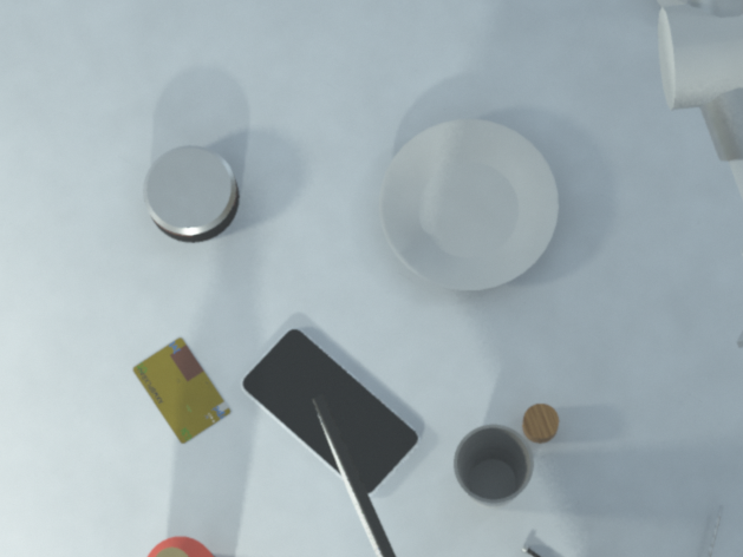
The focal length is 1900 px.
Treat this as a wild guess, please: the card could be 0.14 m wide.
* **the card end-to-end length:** 0.08 m.
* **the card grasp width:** 0.05 m.
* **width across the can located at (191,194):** 0.08 m.
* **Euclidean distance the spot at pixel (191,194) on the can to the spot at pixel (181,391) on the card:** 0.18 m.
